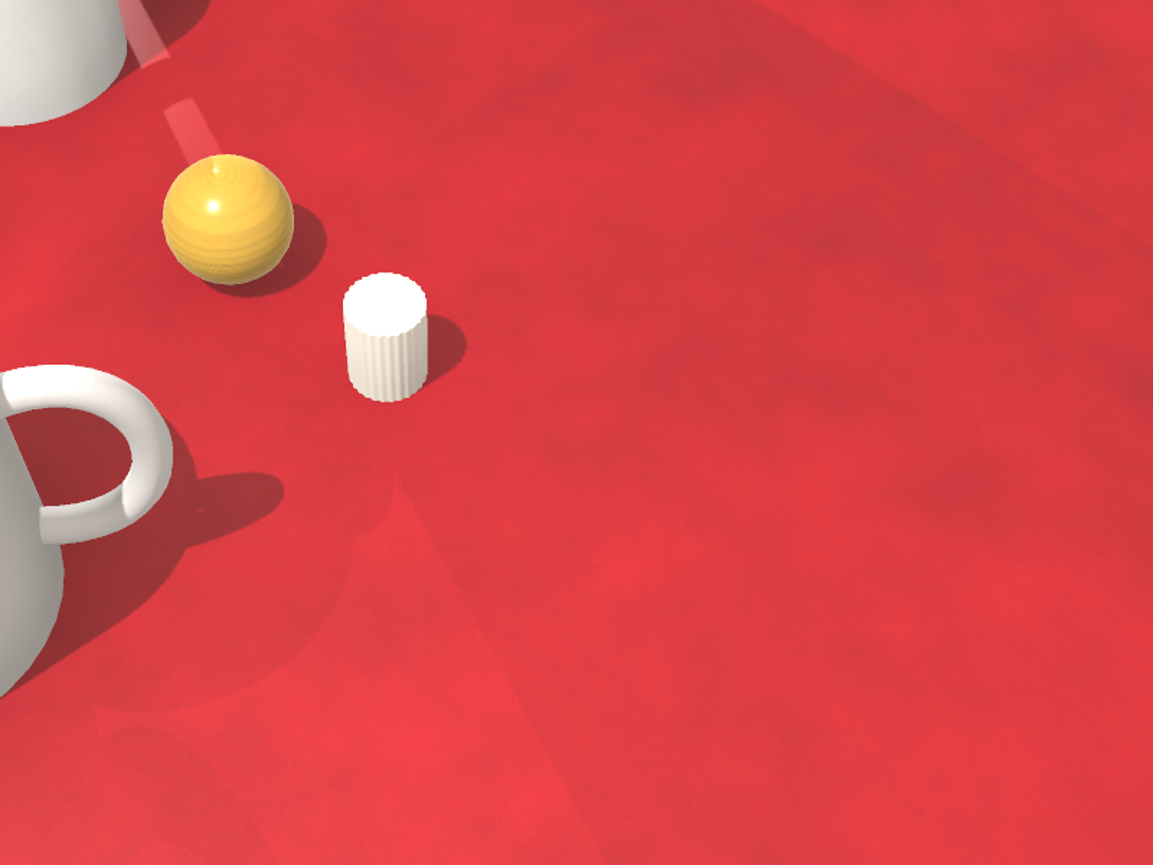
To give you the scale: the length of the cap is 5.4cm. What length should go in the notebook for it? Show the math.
Actual span: about 5.4 cm (from the question)
No estimate is needed, so the answer is 5.4 cm.
